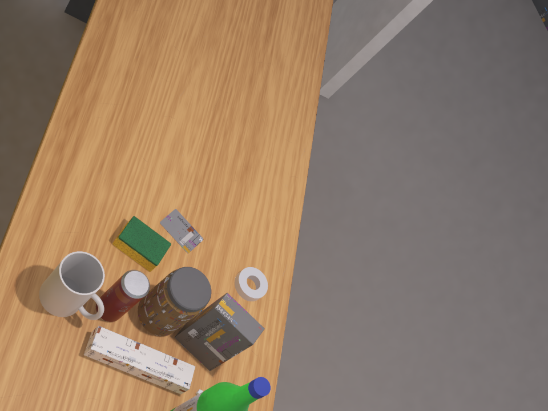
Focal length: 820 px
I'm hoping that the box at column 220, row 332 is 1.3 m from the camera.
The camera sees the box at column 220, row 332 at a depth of 1.5 m.
